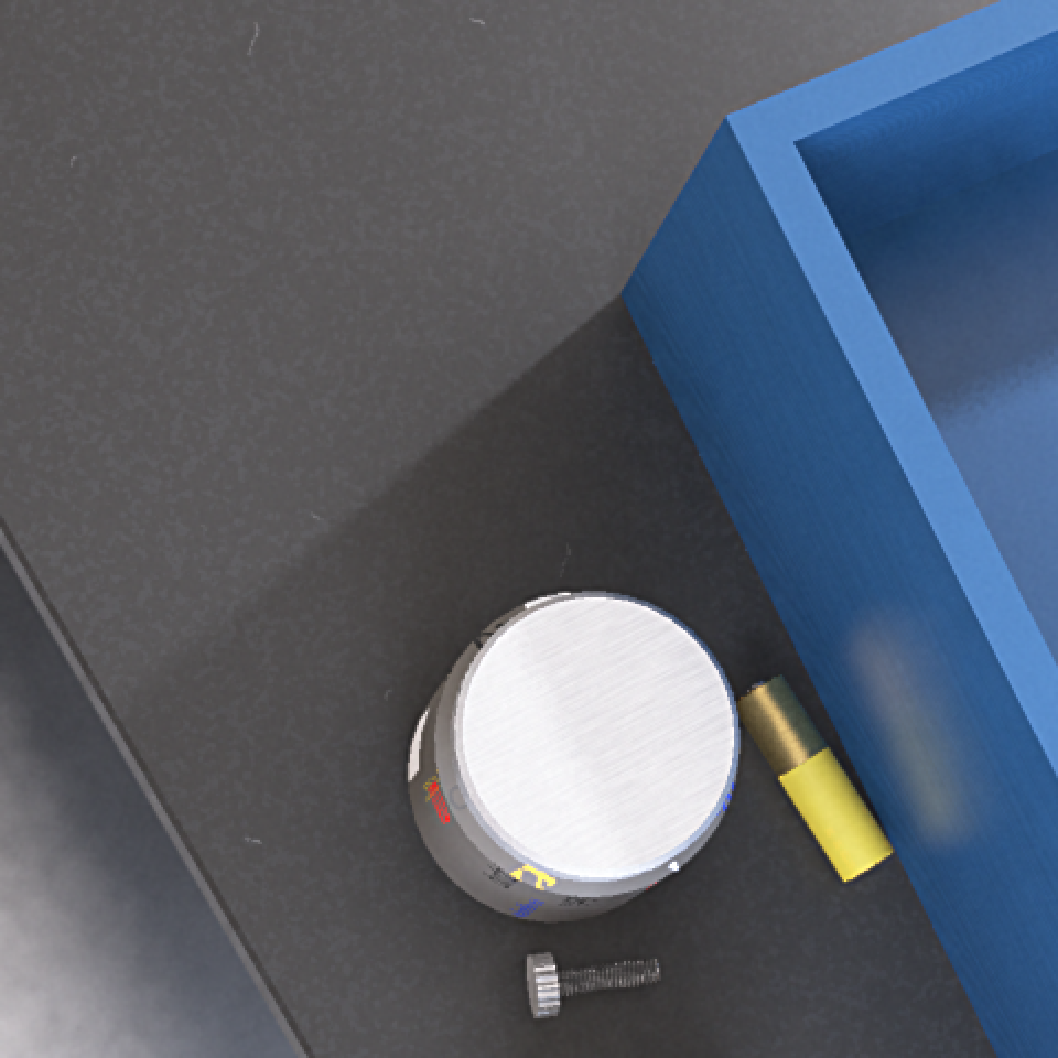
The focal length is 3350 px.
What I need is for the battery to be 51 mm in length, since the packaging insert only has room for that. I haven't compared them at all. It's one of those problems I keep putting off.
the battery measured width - 18 mm.
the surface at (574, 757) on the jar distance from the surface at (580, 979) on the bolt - 100 mm.
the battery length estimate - 66 mm.
